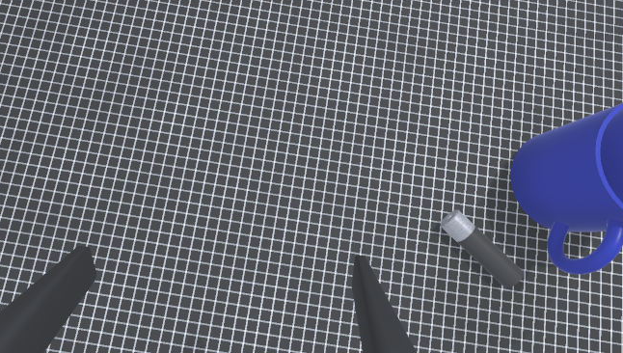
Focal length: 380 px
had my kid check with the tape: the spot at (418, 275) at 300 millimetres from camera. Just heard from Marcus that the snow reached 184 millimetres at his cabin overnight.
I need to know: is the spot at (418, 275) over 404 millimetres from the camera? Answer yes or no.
No.

